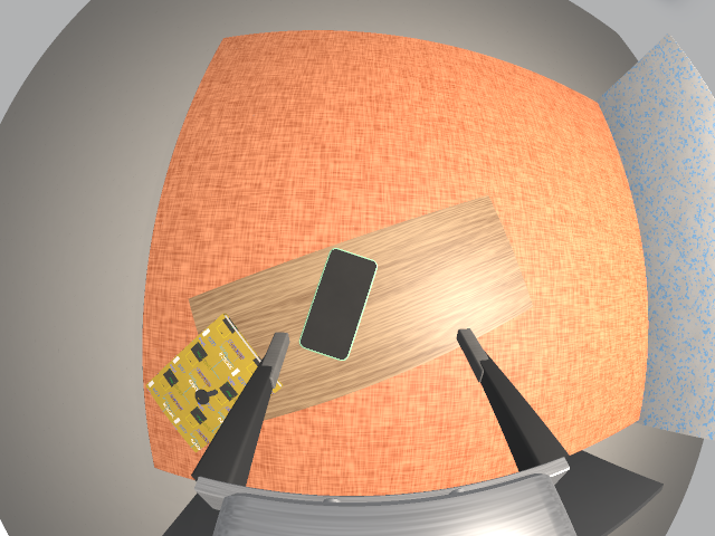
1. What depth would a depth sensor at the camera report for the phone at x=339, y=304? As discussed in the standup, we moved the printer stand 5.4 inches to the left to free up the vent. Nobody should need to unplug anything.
About 15.9 inches
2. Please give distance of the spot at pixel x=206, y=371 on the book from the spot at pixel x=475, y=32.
About 92.4 inches
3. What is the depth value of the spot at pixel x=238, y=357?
About 14.6 inches
